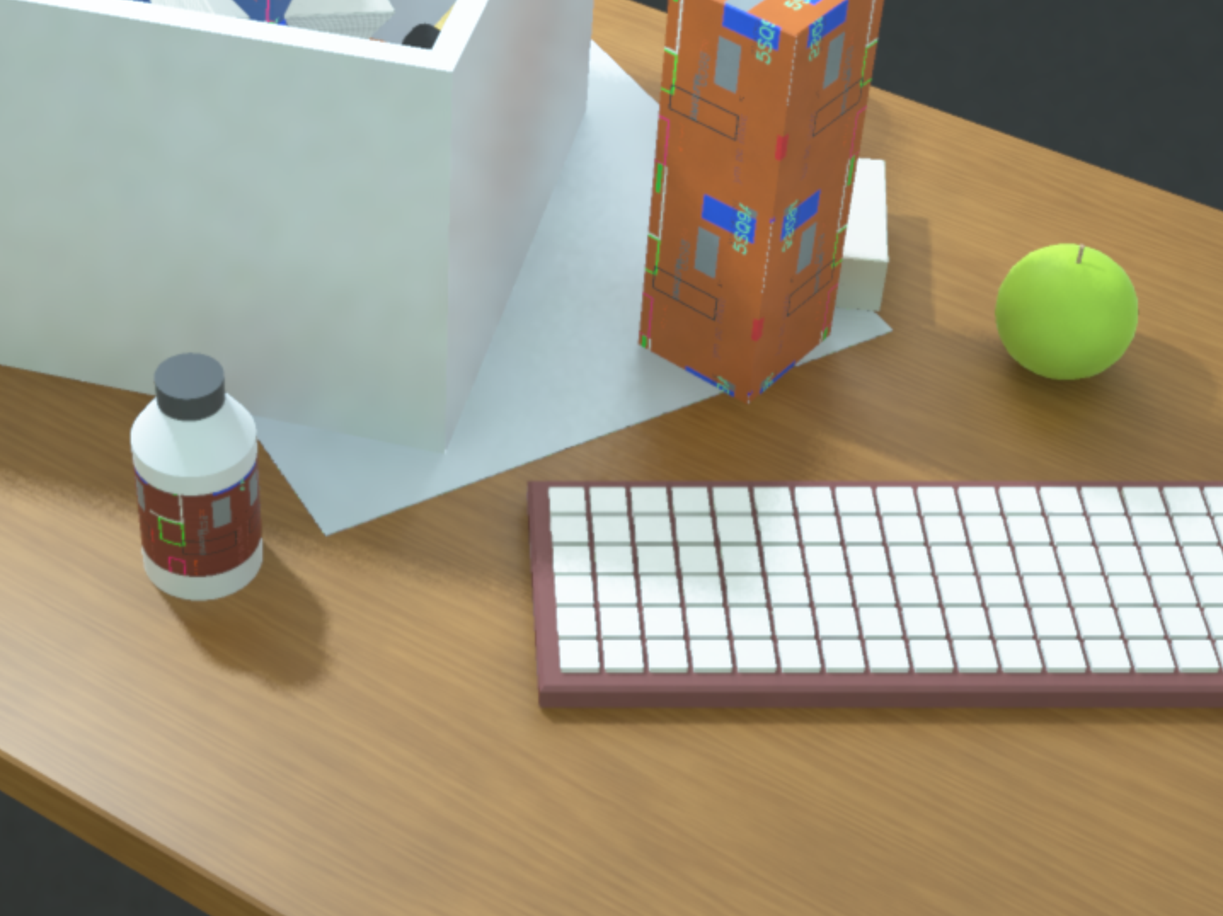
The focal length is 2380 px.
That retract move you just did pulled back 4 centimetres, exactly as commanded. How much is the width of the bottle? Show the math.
Distance ≈ 103.6 cm
Edge pixels: (135, 479), (258, 472)
Span in the image = √((258 - 135)² + (479 - 472)²) = 123 px
Actual span = distance · span in the image / focal length = 103.6 · 123 / 2380 = 5.4 cm
